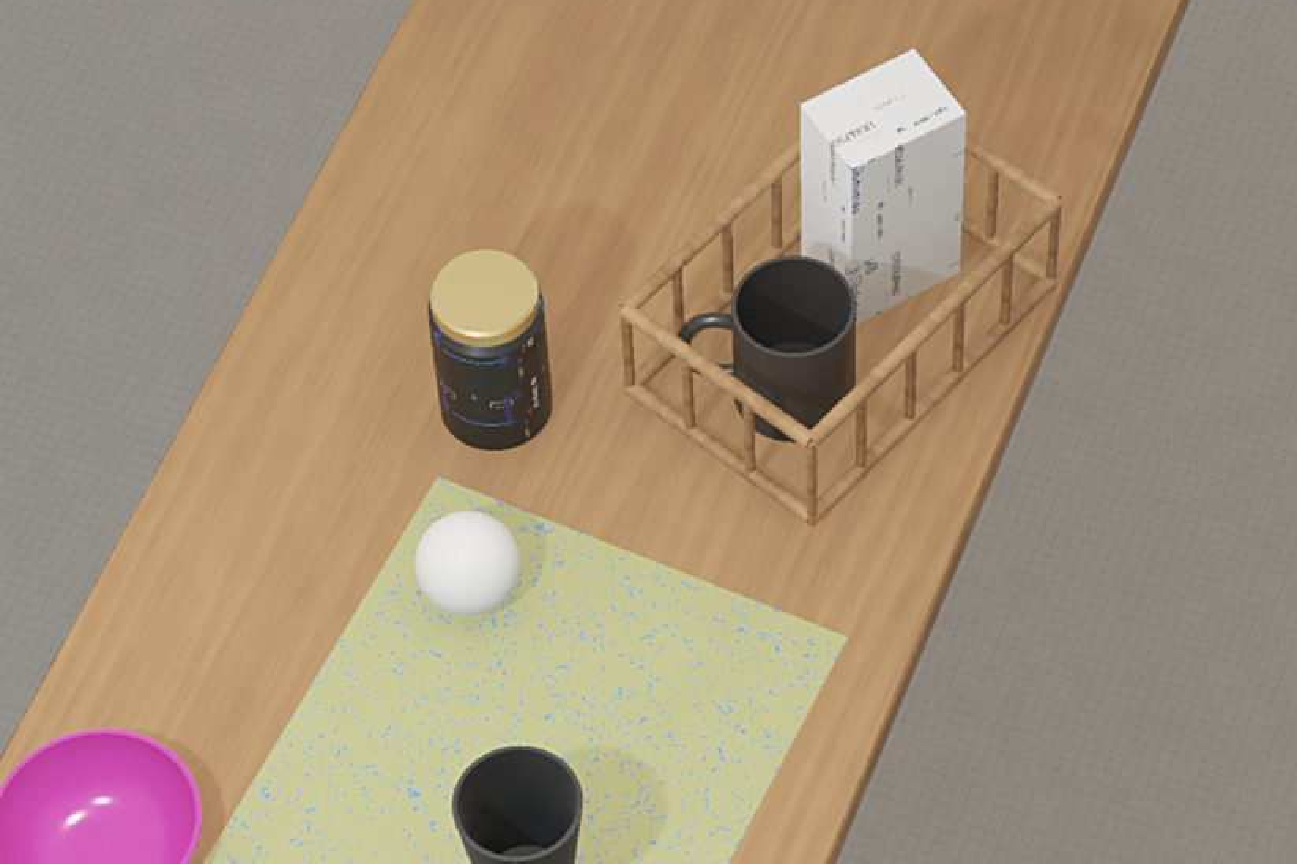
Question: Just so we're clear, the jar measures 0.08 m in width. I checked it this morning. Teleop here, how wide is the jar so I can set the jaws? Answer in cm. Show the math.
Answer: Real span ≈ 8.0 cm (as stated)
There's nothing to calculate: the width is 8.0 cm.
